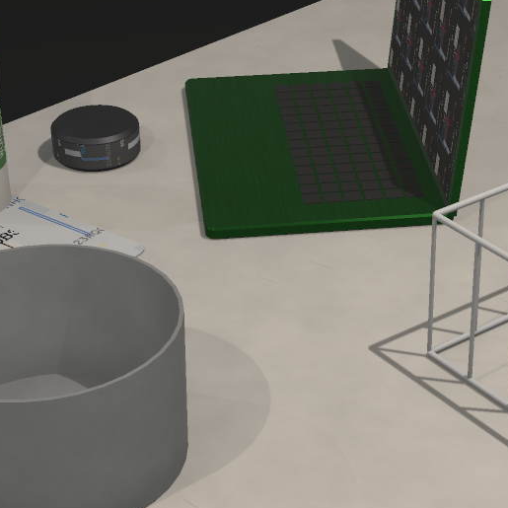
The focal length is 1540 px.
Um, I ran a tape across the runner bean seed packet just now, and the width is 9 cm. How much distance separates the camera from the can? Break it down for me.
Real size ≈ 8.2 cm
Opposite edges: (53, 142), (139, 133)
Size in pixels = sqrt((139 - 53)^2 + (142 - 133)^2) = 86 px
Distance = focal length * real size / size in pixels = 1540 * 8.2 / 86 = 146.8 cm
